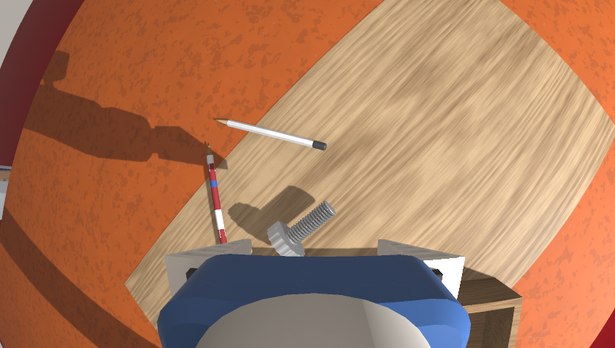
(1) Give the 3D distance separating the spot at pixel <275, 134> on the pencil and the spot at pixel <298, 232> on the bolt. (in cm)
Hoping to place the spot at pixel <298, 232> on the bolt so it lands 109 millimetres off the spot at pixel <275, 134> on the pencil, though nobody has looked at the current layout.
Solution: A straight line from the spot at pixel <275, 134> on the pencil to the spot at pixel <298, 232> on the bolt would be 9.5 centimetres long.
